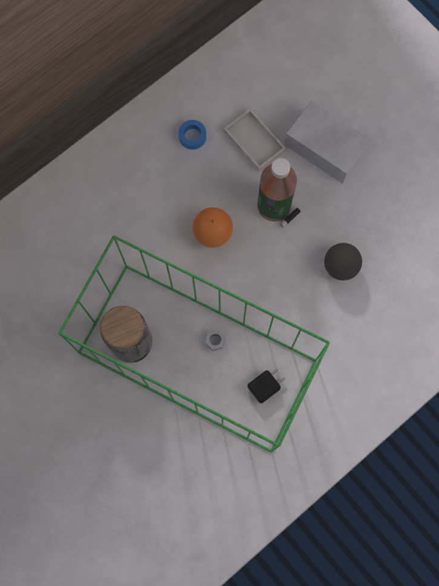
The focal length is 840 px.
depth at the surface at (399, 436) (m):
2.17
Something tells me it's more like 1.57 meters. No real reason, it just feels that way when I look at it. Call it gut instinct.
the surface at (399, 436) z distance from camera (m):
2.17
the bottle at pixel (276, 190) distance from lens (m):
1.4
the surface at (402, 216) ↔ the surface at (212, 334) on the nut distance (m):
0.41
